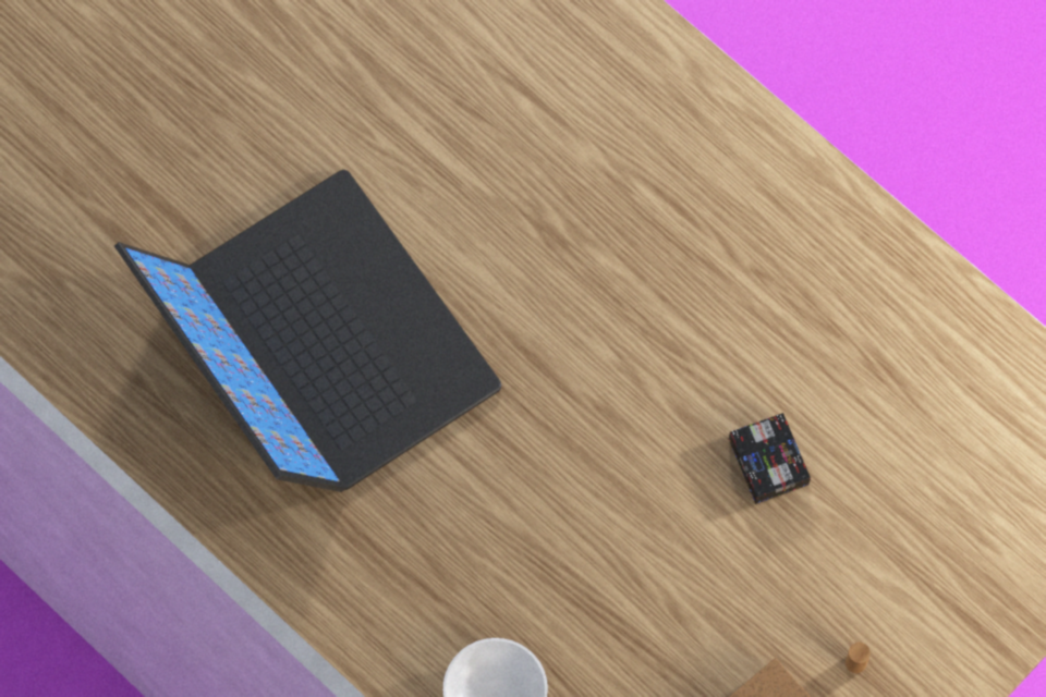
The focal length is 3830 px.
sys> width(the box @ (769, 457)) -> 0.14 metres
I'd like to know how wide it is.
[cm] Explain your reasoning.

Real span = 14.0 cm (given)
There's nothing to calculate: the width is 14.0 cm.
